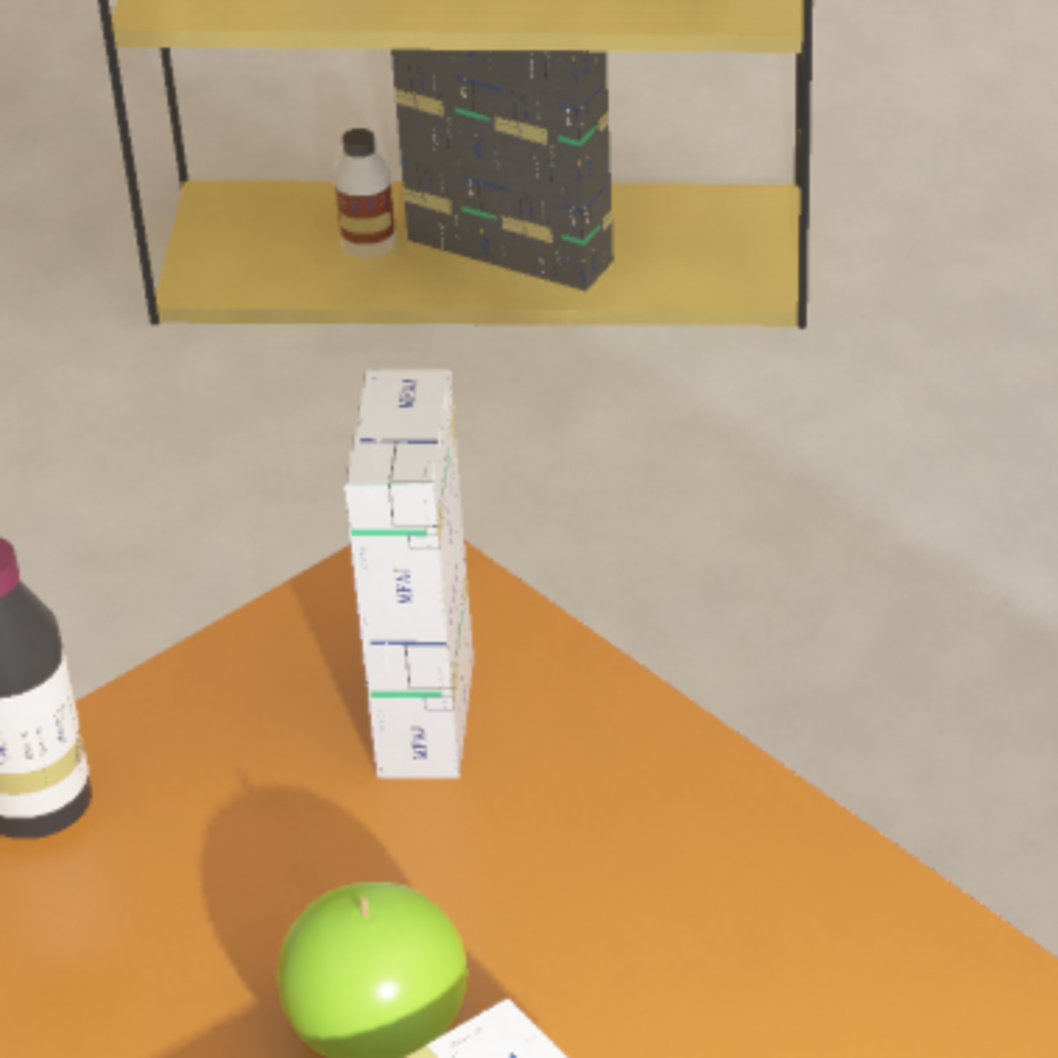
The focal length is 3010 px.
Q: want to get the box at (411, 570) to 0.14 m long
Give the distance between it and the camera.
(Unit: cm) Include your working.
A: Actual size: about 20.0 cm
Edges: (393, 370), (425, 776)
Size in the image = sqrt((425 - 393)^2 + (776 - 370)^2) = 407 px
Depth = focal length * actual size / size in the image = 3010 * 20.0 / 407 = 147.9 cm
